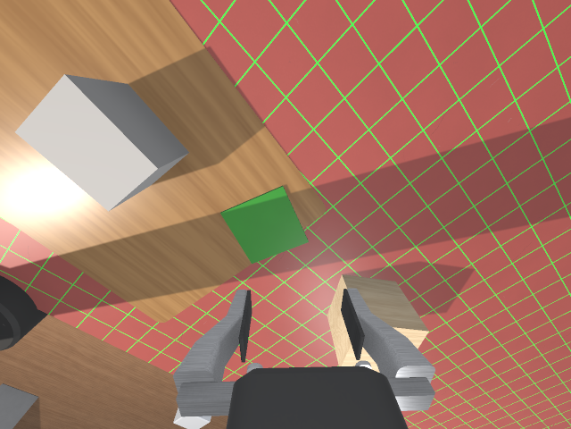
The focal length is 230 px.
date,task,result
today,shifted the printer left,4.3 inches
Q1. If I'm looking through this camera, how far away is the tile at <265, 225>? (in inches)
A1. ~7.4 inches.

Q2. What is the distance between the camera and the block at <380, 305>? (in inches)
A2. ~7.4 inches.

